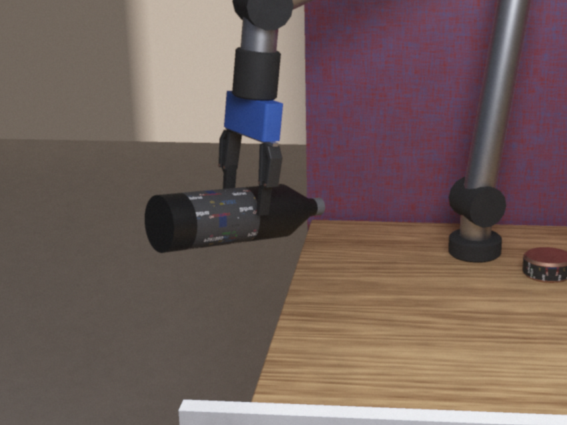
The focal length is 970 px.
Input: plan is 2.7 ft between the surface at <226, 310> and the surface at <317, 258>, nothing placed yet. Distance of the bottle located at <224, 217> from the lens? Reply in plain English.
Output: About 4.9 ft from the camera.
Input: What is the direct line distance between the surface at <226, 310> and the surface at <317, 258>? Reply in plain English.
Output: Around 6.7 ft, point to point.
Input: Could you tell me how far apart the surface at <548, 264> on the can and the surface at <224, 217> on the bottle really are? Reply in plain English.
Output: I get 1.8 ft.
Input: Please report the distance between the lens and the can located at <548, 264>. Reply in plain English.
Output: I'd estimate 5.2 ft.
